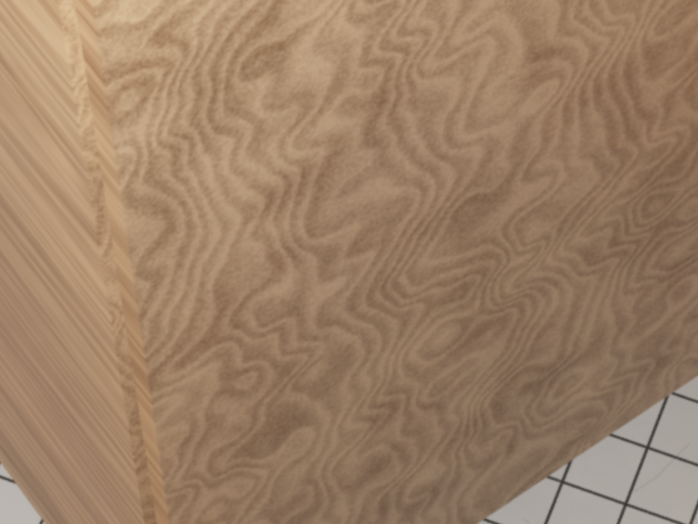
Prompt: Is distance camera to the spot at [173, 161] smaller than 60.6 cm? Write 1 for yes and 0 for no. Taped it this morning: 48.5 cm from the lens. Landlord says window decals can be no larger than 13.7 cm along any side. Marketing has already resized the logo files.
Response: 1

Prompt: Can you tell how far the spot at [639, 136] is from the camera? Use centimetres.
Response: approx. 59.4 cm

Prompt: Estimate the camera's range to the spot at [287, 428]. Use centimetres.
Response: approx. 59.5 cm

